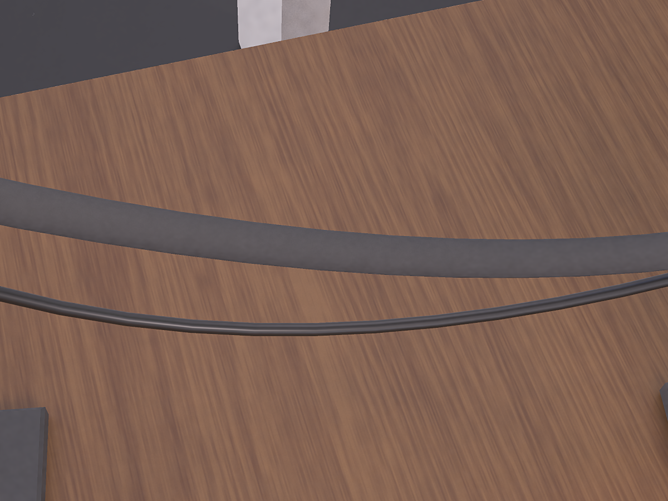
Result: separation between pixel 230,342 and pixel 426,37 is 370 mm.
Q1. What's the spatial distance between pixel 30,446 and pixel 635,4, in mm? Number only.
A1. 708

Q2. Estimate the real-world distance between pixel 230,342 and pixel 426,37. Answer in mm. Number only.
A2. 370

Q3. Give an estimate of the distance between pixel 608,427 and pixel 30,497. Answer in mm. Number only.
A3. 434

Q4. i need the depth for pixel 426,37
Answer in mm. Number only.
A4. 1015

